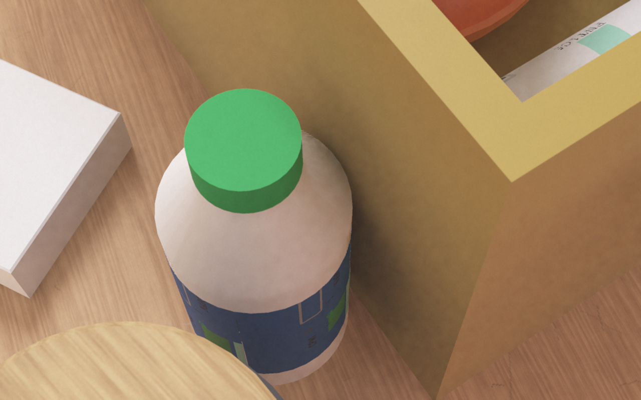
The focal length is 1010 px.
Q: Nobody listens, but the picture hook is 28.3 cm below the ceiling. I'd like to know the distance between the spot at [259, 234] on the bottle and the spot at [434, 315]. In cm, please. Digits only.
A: 6.3
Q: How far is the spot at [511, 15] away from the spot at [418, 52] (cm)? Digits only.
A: 17.7
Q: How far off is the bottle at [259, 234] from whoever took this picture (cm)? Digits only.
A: 26.8
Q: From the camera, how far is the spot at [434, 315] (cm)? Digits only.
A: 29.8
